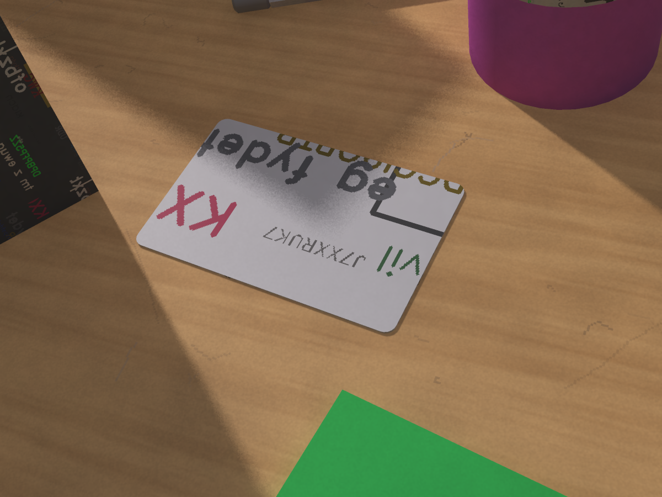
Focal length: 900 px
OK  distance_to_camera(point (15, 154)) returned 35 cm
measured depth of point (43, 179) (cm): 36.6
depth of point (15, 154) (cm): 35
